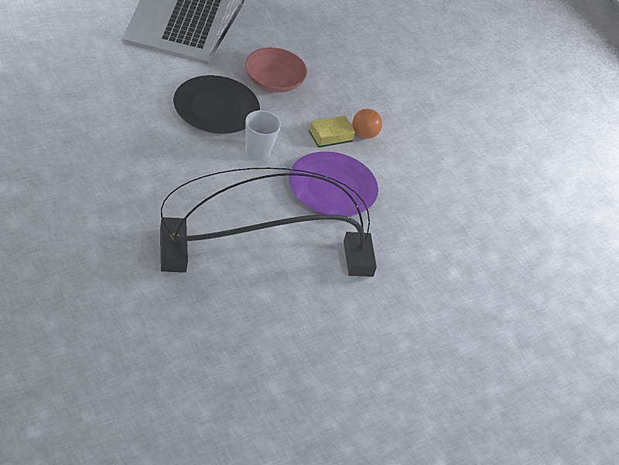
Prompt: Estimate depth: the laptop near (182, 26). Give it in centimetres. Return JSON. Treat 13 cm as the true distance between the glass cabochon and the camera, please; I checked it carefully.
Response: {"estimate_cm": 344}

